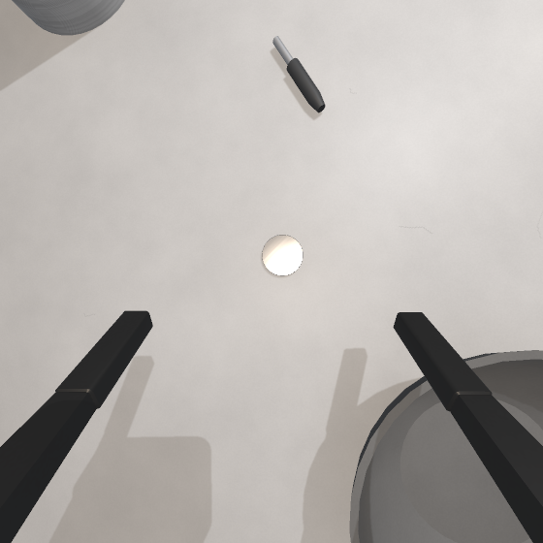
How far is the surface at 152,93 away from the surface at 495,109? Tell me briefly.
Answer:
Estimated: 183 millimeters.
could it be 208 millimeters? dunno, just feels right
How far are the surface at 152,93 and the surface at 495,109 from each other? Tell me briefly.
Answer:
Around 183 millimeters.
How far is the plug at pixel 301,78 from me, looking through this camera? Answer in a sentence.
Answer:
Its depth is about 126 millimeters.
